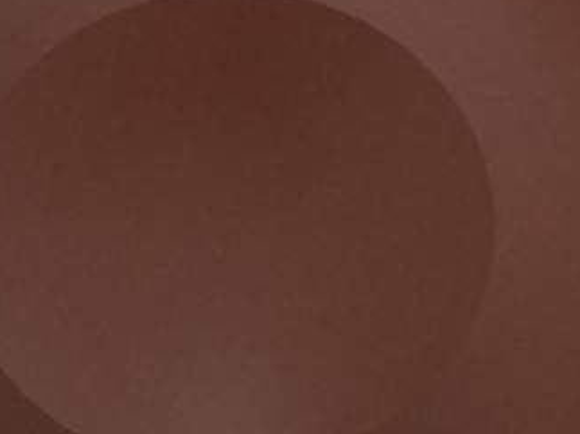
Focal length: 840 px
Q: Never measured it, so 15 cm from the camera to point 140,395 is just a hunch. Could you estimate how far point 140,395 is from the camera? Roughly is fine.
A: Around 21 cm.
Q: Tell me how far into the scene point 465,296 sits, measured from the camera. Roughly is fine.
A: Depth: 21 cm.
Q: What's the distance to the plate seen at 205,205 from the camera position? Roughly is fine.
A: Somewhere near 19 cm.
